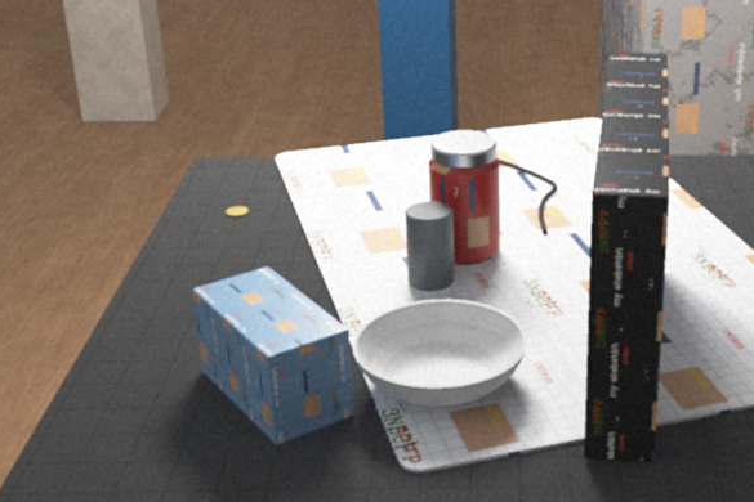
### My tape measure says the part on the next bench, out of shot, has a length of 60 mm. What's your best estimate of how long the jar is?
121 mm

